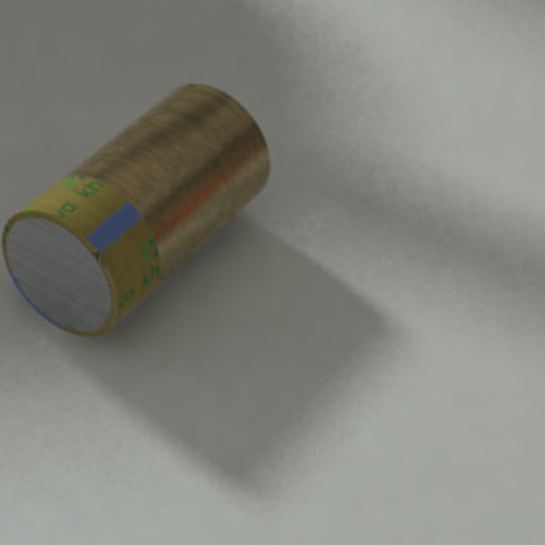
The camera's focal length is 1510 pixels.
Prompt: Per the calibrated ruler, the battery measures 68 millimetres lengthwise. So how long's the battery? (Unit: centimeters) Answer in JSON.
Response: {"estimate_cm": 6.8}

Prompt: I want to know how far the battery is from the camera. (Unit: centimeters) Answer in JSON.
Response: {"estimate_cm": 32.7}

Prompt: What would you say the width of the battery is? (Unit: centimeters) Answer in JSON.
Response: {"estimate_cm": 3.2}

